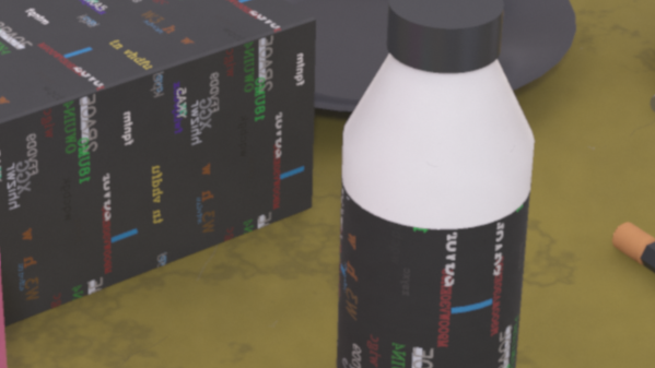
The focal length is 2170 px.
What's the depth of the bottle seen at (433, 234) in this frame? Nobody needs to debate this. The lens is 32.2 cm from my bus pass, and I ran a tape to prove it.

57 cm

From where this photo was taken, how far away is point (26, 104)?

63.5 cm

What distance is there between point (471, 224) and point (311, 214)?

15.8 cm

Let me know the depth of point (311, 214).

72.2 cm

